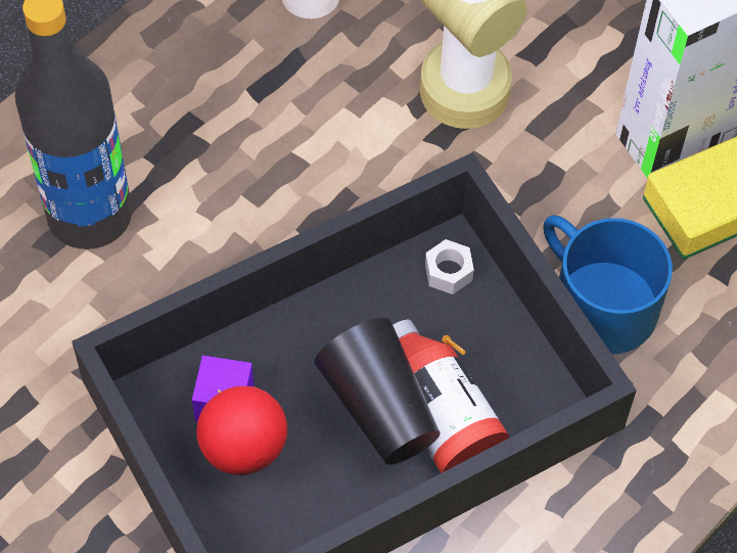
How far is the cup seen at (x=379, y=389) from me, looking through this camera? Looks like 150cm.
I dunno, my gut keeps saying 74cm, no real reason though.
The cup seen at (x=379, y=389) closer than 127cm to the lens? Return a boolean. False
